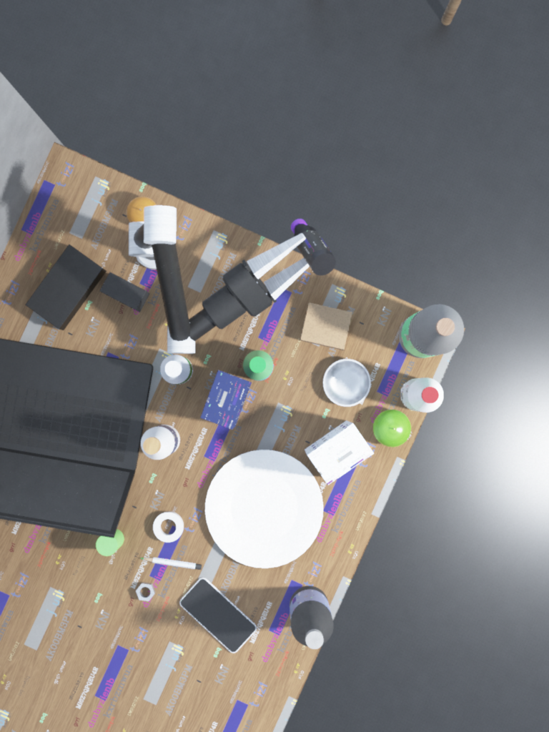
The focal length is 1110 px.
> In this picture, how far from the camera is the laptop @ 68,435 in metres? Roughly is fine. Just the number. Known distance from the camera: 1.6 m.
1.6
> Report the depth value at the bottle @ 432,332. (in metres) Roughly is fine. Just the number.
1.4
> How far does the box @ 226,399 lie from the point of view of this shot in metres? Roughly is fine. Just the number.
1.5
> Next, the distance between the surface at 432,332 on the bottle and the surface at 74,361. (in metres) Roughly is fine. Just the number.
0.5
